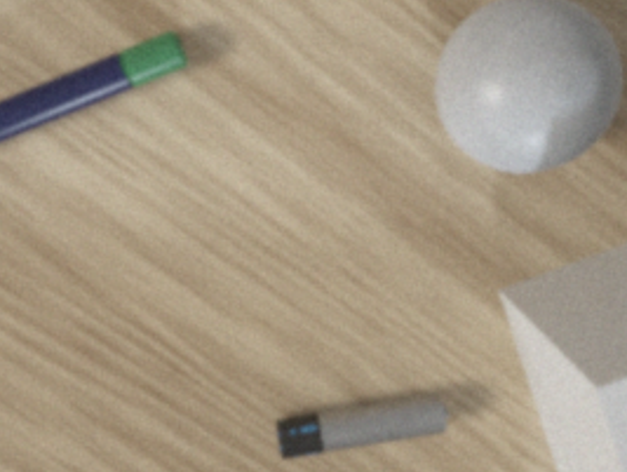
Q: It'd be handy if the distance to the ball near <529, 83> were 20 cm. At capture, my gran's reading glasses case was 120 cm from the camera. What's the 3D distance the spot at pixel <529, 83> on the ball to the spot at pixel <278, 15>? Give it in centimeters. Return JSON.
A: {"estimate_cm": 6}
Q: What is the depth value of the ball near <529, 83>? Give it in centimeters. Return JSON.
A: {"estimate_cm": 17}
